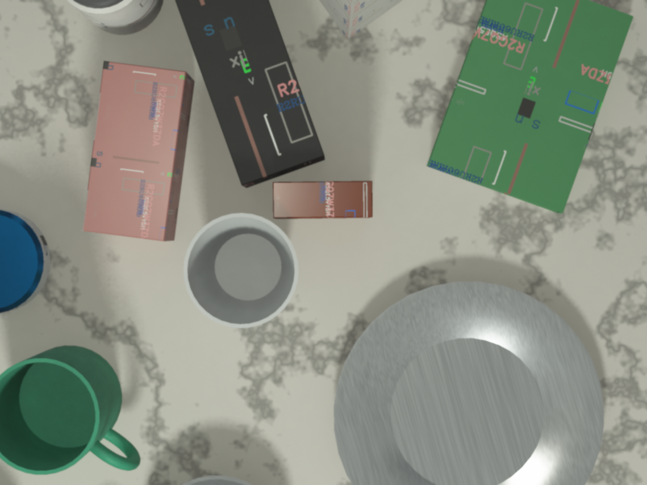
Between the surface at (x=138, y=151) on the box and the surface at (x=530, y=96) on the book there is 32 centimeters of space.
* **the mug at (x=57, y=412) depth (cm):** 115
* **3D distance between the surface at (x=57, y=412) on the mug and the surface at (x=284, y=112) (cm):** 32
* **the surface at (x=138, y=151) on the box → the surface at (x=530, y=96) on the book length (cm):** 32
